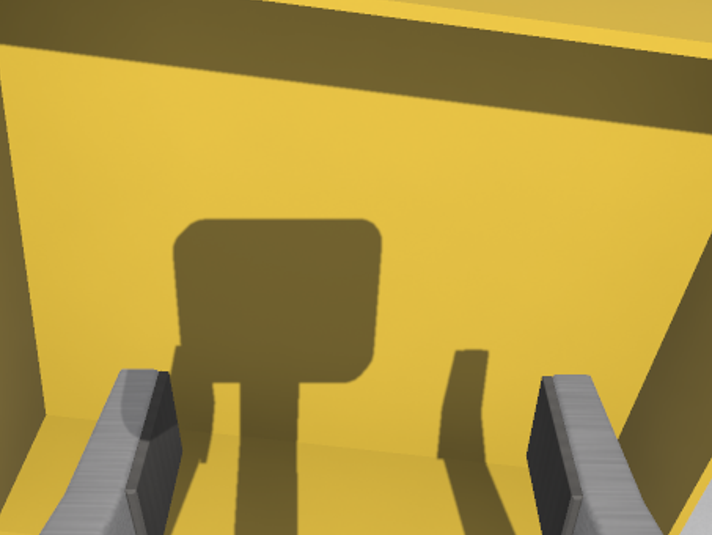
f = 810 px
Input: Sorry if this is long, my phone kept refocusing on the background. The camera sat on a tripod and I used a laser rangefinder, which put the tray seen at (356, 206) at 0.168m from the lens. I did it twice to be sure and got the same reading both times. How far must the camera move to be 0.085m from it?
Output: That comes to 0.083m.
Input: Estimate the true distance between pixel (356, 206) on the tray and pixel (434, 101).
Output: 0.029m
